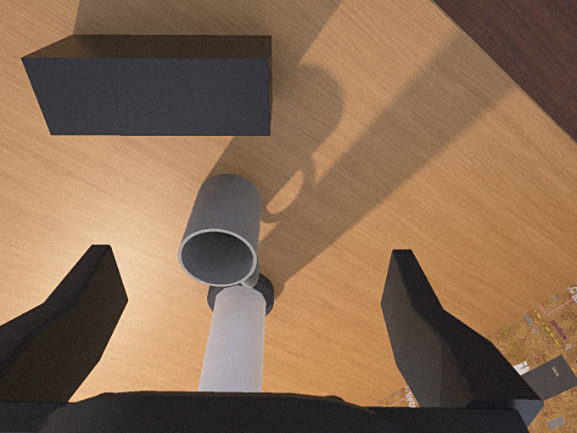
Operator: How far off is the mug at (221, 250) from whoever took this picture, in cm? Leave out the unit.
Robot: 41.6
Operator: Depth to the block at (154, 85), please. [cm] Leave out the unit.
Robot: 27.5
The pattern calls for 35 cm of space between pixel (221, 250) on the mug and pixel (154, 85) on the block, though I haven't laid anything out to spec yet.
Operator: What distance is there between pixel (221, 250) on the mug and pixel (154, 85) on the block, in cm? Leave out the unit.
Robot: 19.6
